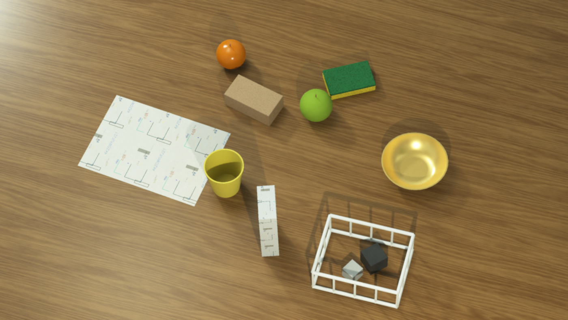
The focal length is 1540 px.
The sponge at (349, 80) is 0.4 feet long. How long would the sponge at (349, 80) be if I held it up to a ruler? The stated value is 0.4 feet.
